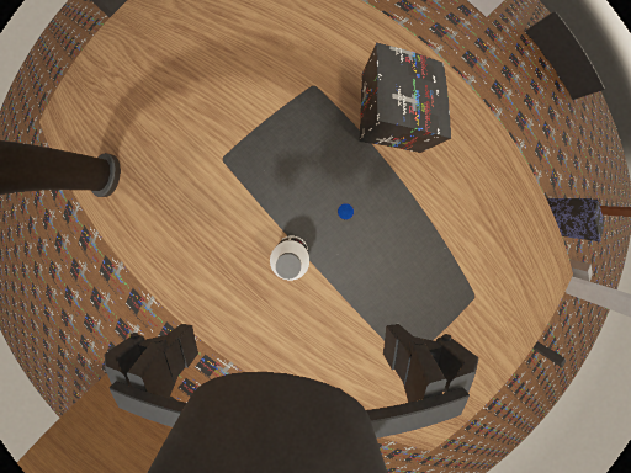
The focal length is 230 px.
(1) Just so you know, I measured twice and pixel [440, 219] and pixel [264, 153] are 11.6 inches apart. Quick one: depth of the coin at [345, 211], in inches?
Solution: 13 inches.
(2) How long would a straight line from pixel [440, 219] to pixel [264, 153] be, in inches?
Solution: 11.6 inches.
